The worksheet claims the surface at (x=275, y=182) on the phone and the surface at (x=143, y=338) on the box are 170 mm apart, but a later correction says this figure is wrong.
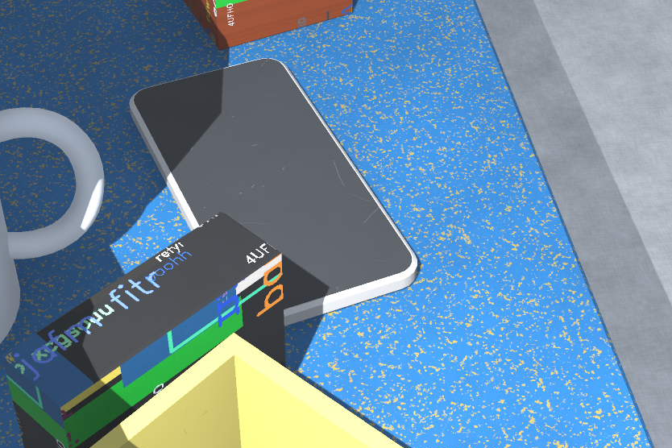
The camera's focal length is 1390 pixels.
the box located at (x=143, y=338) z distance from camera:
405 mm.
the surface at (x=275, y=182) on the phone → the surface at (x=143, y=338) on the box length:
153 mm.
